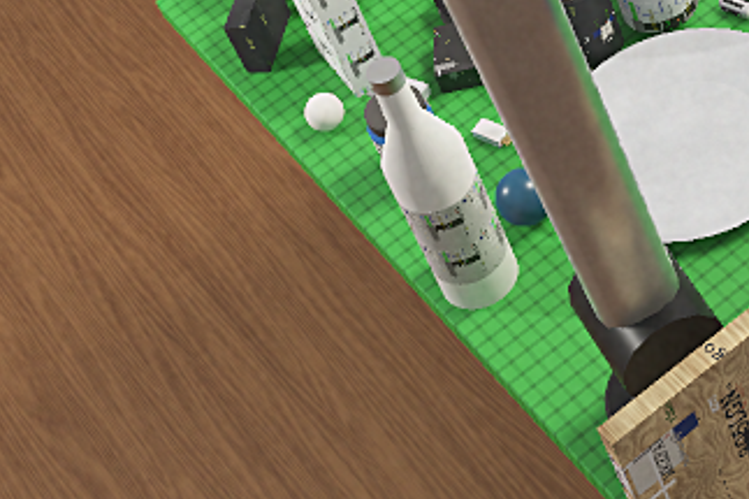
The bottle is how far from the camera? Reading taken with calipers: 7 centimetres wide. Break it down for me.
Real span = 7.0 cm (from the question)
Endpoints: (397, 200), (472, 163)
Span in pixels = √((472 - 397)² + (200 - 163)²) = 84 px
Focal length ≈ 2040 px
Depth = focal length · real span / span in pixels = 2040 · 7.0 / 84 = 170.0 cm
